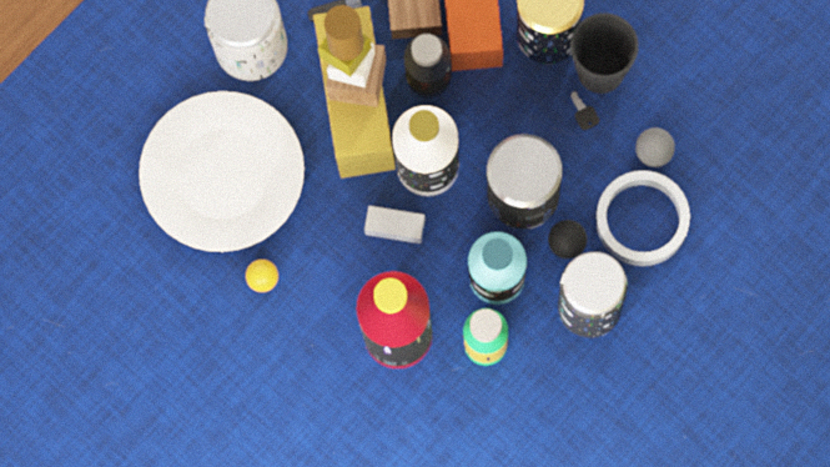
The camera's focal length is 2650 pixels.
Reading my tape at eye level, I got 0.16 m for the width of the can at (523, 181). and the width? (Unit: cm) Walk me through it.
True size ≈ 16.0 cm, as given
There's nothing to calculate: the width is 16.0 cm.
